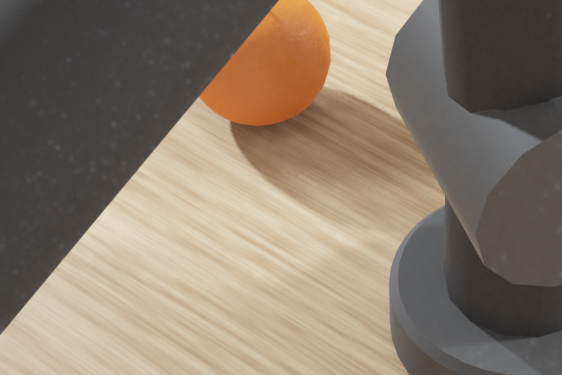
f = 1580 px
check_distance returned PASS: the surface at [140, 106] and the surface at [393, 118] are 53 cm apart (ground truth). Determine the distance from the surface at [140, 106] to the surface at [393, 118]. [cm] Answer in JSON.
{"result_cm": 53}
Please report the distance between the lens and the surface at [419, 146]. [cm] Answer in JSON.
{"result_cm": 84.4}
